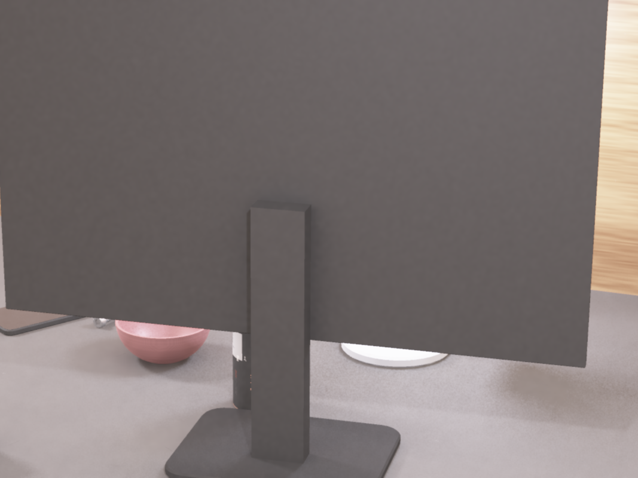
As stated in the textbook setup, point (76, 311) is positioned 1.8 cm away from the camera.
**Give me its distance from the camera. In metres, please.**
I think there's been a mix-up: it looks like 1.84 m, not 1.8 cm.

